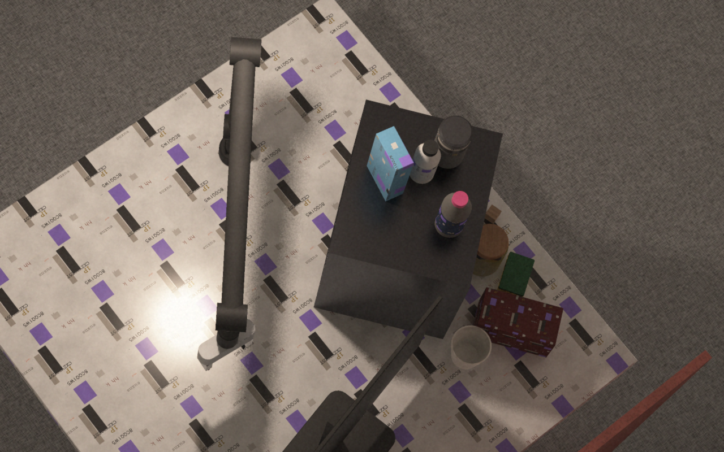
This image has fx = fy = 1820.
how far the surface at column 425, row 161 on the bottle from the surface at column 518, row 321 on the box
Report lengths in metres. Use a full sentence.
Taking depth into account, the surface at column 425, row 161 on the bottle and the surface at column 518, row 321 on the box are 0.48 m apart.

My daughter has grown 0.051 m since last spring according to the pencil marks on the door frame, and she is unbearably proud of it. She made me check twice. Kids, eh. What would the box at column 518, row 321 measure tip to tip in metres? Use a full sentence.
Along its longest axis, the box at column 518, row 321 measures 0.17 m.

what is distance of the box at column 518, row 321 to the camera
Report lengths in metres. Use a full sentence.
The range from the camera to the box at column 518, row 321 is 3.78 m.

